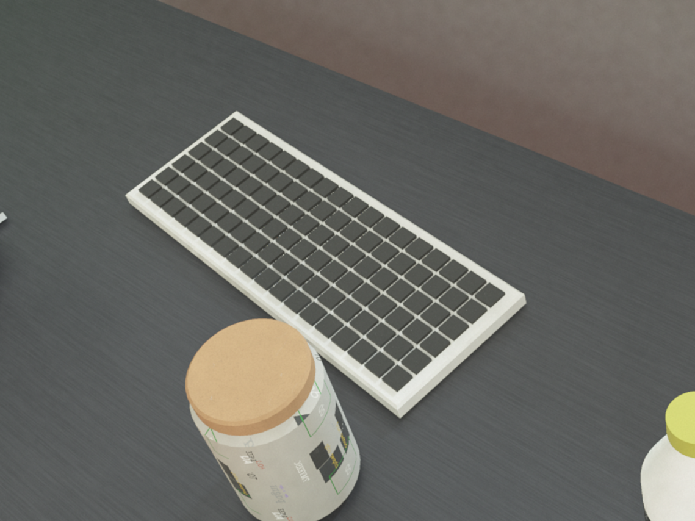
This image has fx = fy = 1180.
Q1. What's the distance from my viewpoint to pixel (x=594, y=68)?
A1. 129 cm

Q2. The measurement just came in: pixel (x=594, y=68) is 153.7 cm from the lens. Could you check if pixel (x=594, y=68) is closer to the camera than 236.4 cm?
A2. yes

